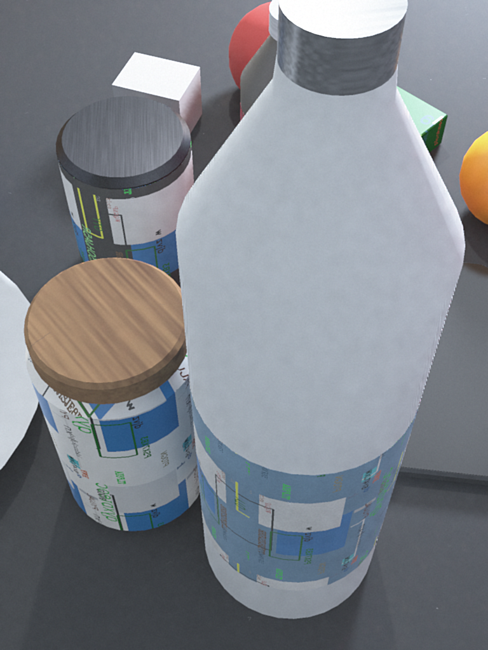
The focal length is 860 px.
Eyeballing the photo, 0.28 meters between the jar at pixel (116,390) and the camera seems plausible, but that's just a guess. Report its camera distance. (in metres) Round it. ~0.34 meters
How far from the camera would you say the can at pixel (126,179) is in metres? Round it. ~0.45 meters
